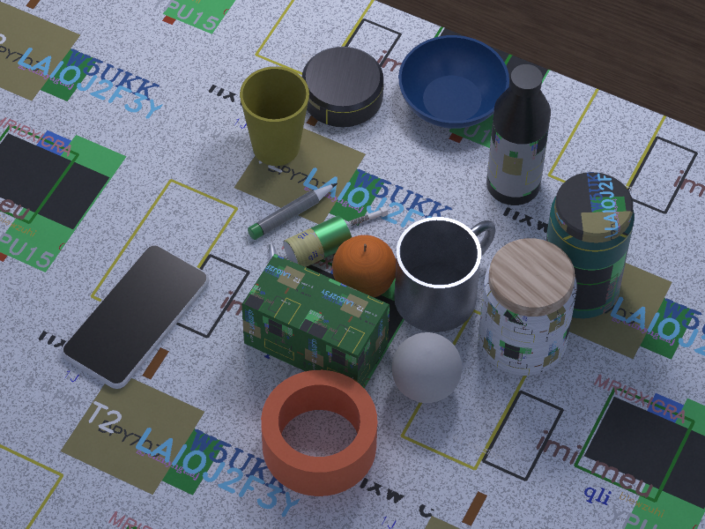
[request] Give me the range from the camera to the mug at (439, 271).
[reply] That's 2.16 meters.
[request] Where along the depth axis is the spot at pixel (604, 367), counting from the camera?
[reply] Depth: 2.11 meters.
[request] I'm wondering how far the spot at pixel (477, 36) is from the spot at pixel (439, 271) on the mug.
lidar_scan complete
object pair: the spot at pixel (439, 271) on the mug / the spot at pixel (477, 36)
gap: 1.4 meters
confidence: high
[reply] The stated value is 1.4 meters.
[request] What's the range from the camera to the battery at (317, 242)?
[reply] The depth is 2.14 meters.
